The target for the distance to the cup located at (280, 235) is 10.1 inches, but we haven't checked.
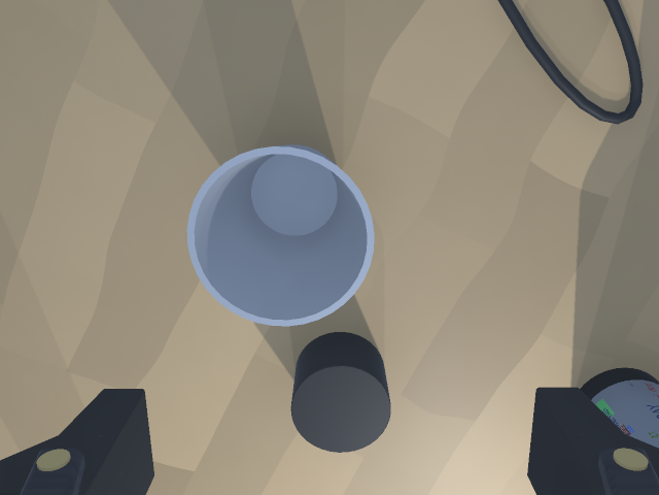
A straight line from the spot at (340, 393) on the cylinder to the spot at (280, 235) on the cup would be 3.7 inches long.
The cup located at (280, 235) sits 13.3 inches from the camera.
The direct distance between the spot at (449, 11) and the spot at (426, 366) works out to 8.2 inches.
